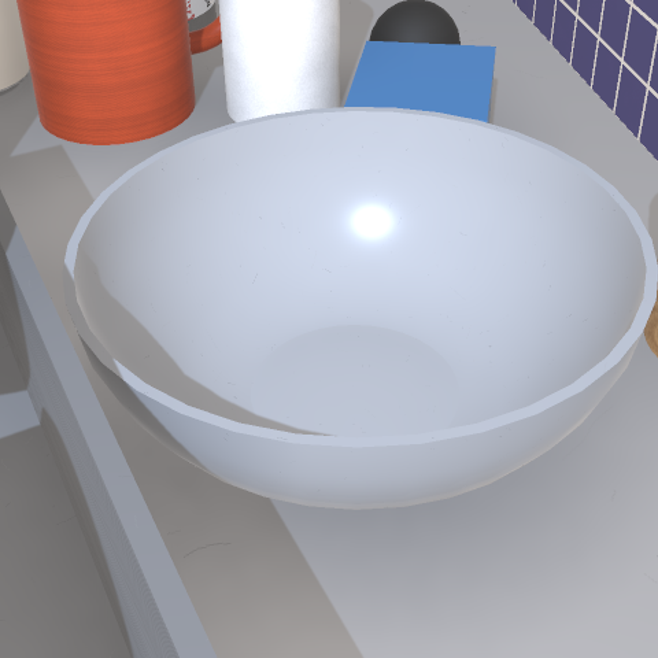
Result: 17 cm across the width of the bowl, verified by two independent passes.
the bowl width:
17 cm
